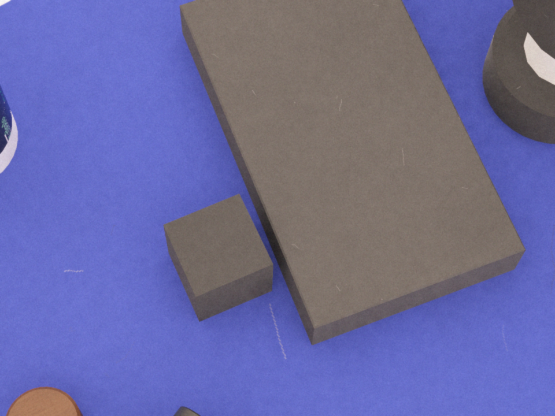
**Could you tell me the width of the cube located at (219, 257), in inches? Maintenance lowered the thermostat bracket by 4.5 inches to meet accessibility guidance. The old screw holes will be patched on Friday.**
Around 1.6 inches across.

